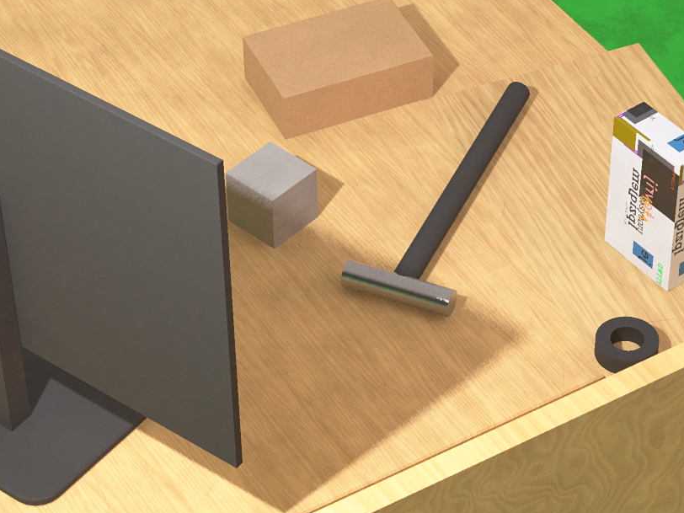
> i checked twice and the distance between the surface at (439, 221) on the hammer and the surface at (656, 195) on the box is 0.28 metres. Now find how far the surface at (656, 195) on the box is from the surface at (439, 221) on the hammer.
0.28 metres
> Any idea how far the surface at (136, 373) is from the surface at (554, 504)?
0.63 metres
